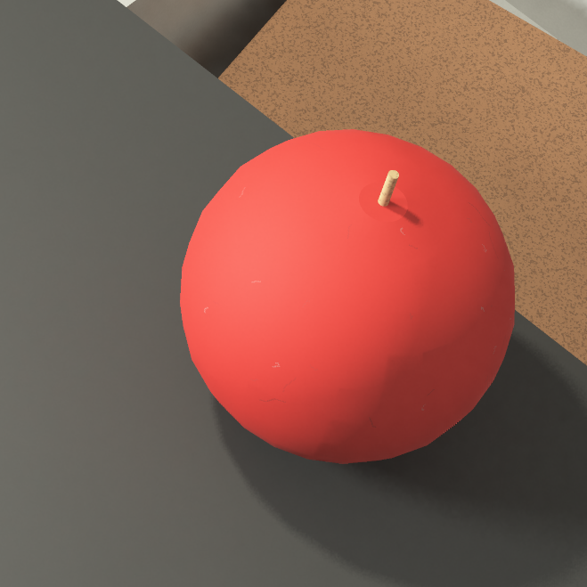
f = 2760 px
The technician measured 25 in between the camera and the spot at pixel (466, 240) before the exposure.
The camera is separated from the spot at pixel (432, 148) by 32.6 in.
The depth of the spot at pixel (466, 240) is 25 in.
